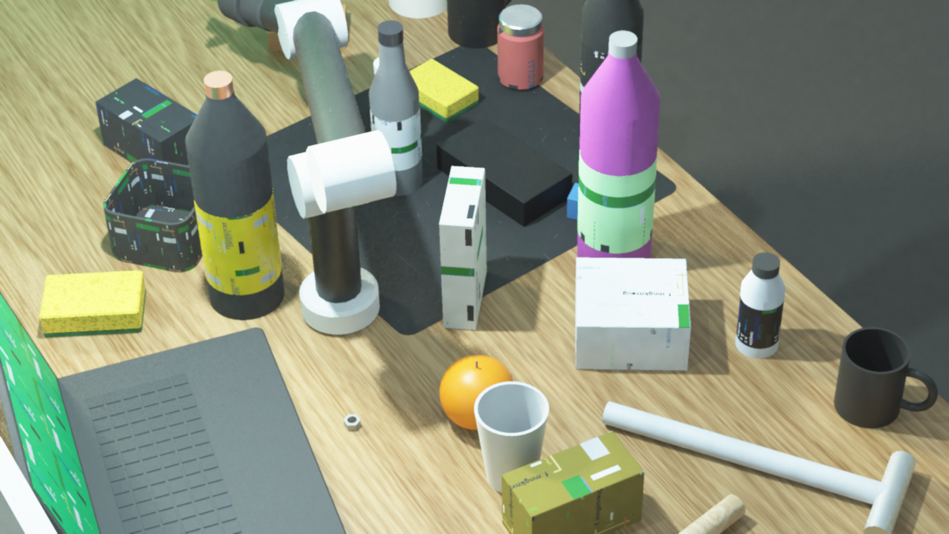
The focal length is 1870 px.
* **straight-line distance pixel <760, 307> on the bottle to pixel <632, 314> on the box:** 14 cm.
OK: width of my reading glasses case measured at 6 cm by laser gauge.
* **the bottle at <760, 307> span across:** 5 cm.
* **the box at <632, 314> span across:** 13 cm.
